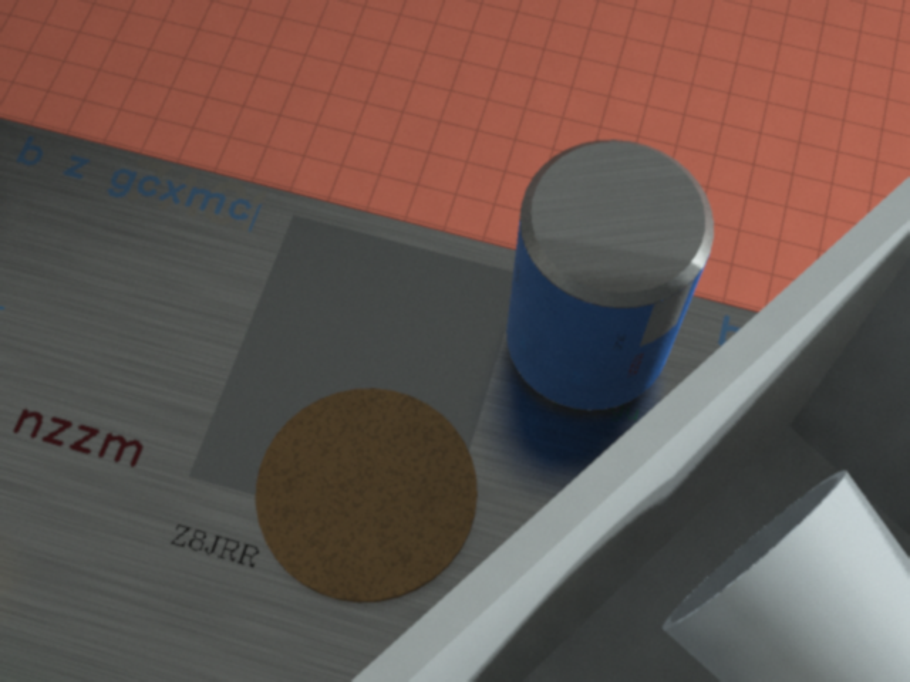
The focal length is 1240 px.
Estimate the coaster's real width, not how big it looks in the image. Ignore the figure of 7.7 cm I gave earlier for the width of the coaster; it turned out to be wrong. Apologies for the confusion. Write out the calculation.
Distance from the camera ~ 53.2 cm
Opposite edges: (256, 495), (477, 495)
Span in the image = 477 - 256 = 221 px
Physical span = distance from the camera * span in the image / focal length = 53.2 * 221 / 1240 = 9.5 cm
